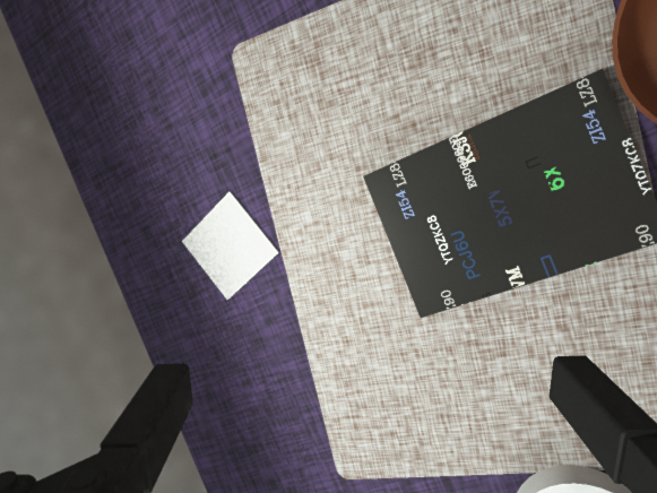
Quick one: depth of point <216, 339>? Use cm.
46.7 centimeters.
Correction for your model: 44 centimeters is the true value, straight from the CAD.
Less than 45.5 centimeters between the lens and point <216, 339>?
Yes.
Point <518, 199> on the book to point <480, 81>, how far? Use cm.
9 centimeters.
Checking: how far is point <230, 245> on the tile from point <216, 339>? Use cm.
9.3 centimeters.
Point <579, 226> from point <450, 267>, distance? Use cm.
9 centimeters.
